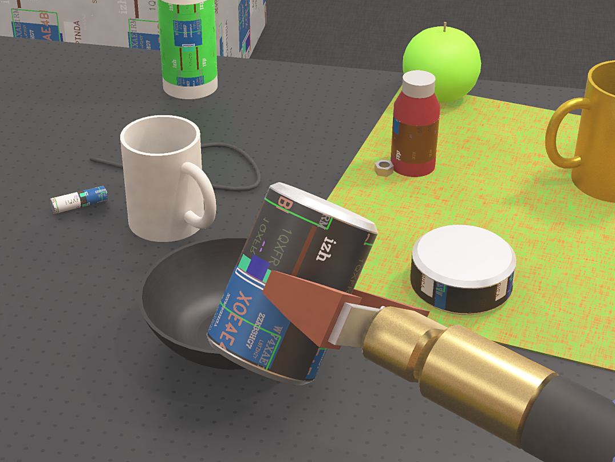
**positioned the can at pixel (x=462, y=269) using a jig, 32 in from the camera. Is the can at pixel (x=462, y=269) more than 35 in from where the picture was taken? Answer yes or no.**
no

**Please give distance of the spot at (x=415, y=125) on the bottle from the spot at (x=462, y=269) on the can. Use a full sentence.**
Measured point to point, the spot at (x=415, y=125) on the bottle and the spot at (x=462, y=269) on the can are 6.7 in apart.

